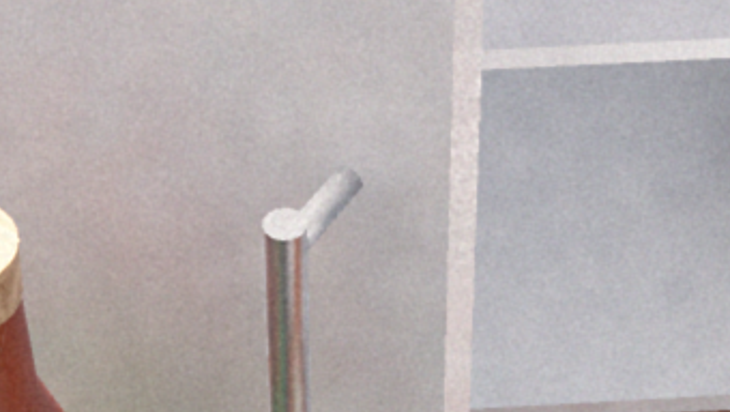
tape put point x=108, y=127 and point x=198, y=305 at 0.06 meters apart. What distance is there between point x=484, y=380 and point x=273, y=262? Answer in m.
0.262
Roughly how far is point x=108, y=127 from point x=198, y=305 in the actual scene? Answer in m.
0.06
